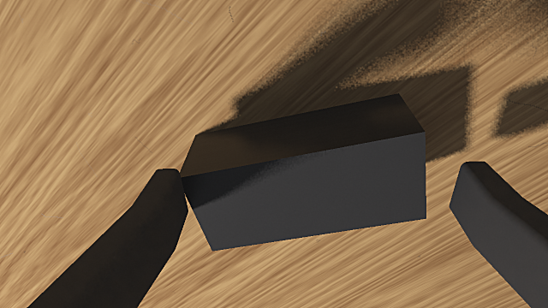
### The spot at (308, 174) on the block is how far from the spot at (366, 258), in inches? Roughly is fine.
Approximately 4 inches.

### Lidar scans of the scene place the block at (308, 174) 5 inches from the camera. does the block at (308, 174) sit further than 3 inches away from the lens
Yes.

